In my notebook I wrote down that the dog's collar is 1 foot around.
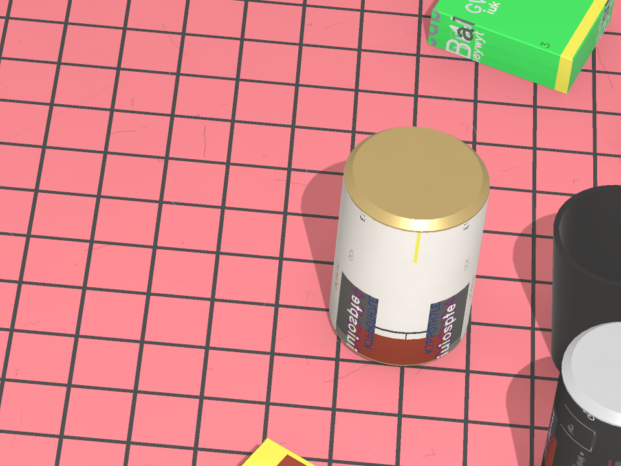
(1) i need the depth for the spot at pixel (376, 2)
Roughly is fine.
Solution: approximately 6 feet
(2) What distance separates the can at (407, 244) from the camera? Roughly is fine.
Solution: approximately 5 feet
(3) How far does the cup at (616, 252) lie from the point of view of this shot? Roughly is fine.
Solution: approximately 5 feet
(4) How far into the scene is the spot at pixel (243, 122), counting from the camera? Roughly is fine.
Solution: approximately 5 feet
